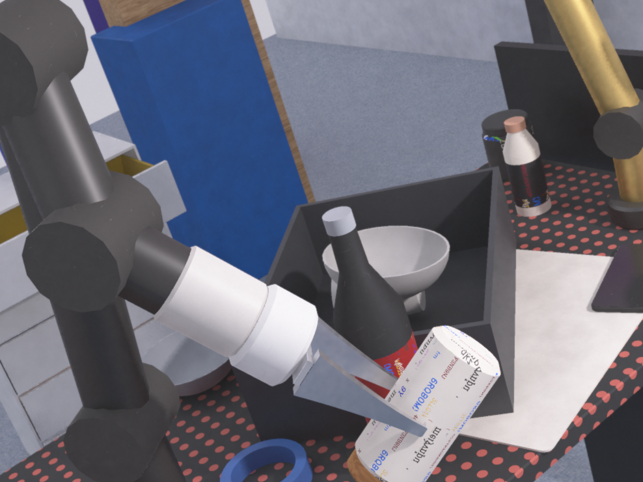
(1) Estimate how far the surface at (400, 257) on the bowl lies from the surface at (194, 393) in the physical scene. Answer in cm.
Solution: The segment joining the surface at (400, 257) on the bowl and the surface at (194, 393) has a length of 32.2 centimeters.
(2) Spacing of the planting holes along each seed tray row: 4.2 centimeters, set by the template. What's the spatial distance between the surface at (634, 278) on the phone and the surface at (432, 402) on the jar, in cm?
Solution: The distance from the surface at (634, 278) on the phone to the surface at (432, 402) on the jar is 53.6 centimeters.
